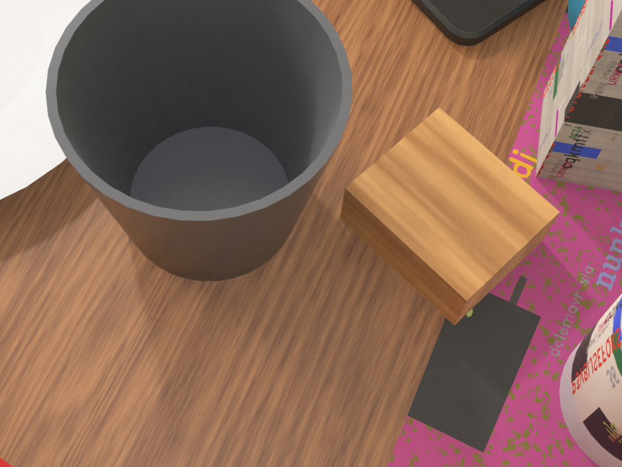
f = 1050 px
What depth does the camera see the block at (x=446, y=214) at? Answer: 355 millimetres
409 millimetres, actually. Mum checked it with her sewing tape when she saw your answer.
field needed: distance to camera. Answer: 409 millimetres
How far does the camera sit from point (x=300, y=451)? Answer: 395 millimetres
